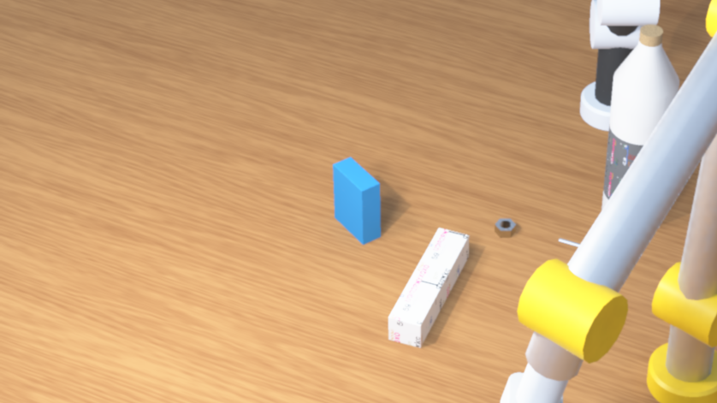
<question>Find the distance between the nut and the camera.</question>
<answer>2.34 m.</answer>
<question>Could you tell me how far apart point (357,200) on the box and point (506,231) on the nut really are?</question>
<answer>0.21 m.</answer>
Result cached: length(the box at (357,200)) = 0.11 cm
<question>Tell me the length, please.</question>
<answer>That 0.11 cm doesn't fit this picture. I'd estimate 0.11 m.</answer>
